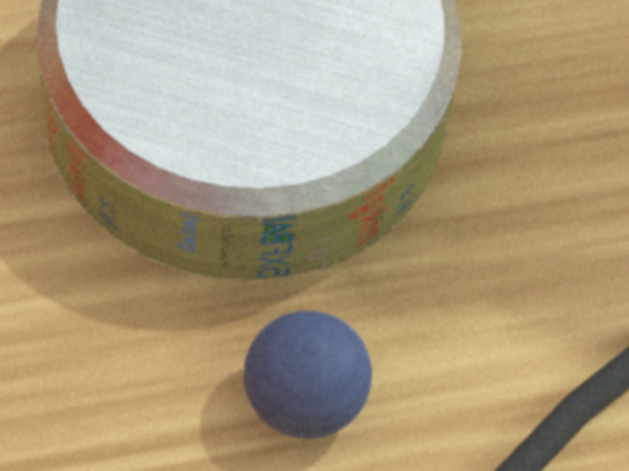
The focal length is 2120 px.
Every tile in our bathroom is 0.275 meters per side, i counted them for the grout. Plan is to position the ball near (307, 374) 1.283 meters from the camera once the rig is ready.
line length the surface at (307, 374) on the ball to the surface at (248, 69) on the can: 0.063 meters
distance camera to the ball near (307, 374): 0.398 meters
